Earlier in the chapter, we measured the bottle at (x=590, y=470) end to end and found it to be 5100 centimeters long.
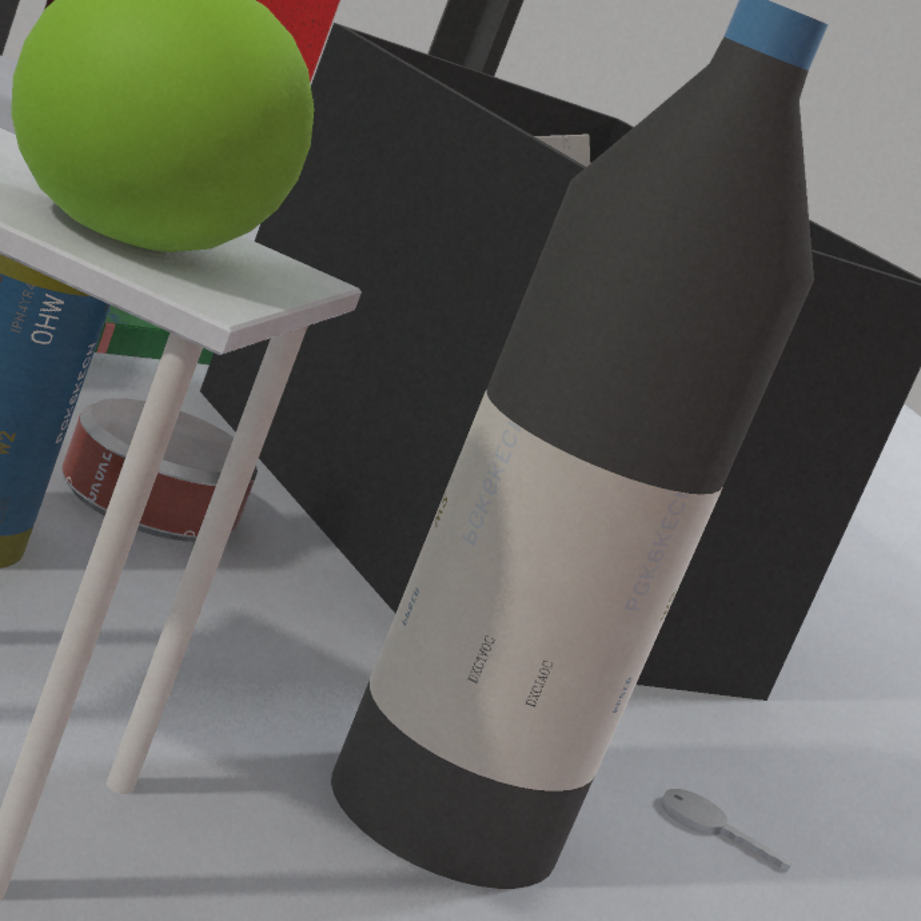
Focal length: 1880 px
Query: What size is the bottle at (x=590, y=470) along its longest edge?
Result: Roughly 31.2 centimeters. The 5100 centimeters figure must have the wrong number or unit.
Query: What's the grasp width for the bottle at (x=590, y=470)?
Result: 8.6 centimeters
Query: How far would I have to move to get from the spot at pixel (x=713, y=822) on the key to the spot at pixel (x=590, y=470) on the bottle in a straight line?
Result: 22.2 centimeters
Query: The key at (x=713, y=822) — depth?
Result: 76.2 centimeters
